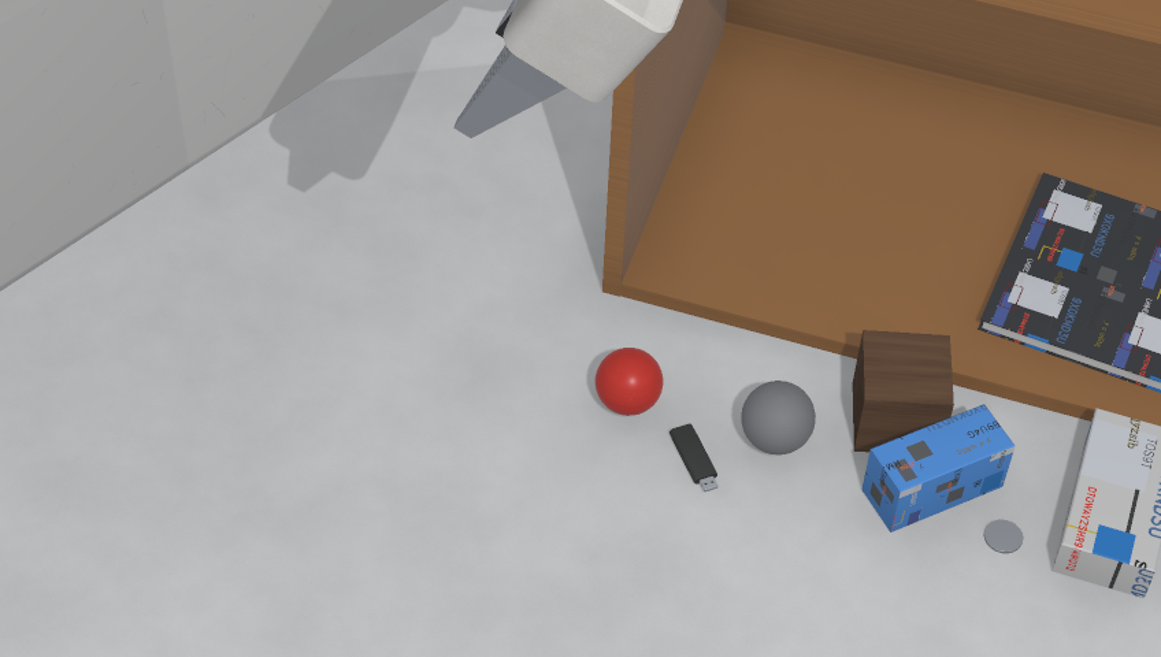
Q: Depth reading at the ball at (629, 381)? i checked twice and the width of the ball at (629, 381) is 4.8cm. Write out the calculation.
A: Physical span = 4.8 cm, as given
Edges: (596, 381), (663, 381)
Apparent span = 663 - 596 = 67 px
Focal length ≈ 2250 px
Distance from the camera = focal length · physical span / apparent span = 2250 · 4.8 / 67 = 161.2 cm
